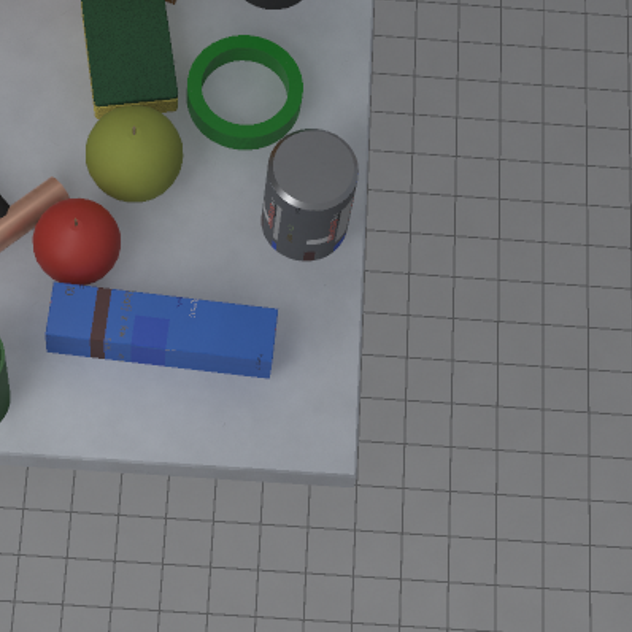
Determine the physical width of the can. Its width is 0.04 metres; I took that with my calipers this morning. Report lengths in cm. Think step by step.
True span = 4.0 cm, as given
So the width is 4.0 cm.
